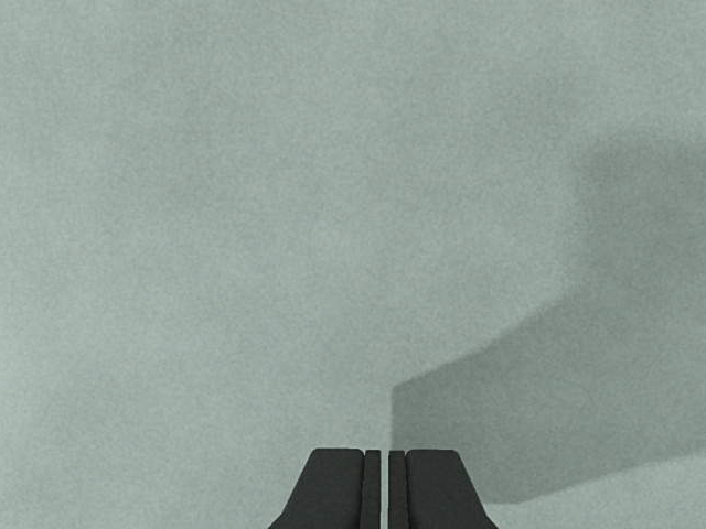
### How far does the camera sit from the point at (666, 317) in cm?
Maybe 12.8cm.

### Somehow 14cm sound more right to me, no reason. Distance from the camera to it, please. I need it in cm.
Its depth is about 12.8cm.

